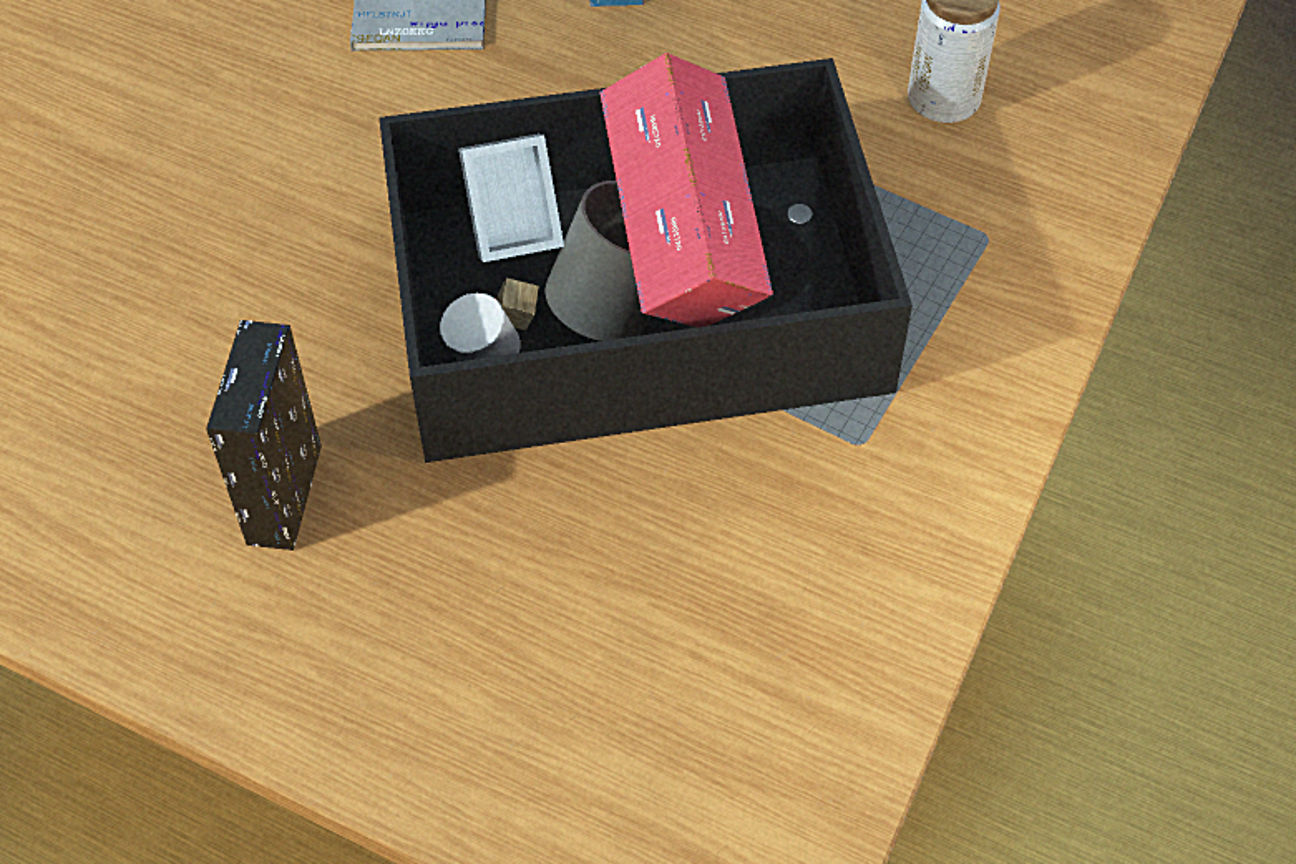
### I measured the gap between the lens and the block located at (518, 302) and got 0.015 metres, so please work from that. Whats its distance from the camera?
I think there's been a mix-up: it looks like 1.53 metres, not 0.015 metres.

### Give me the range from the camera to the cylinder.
1.48 metres.

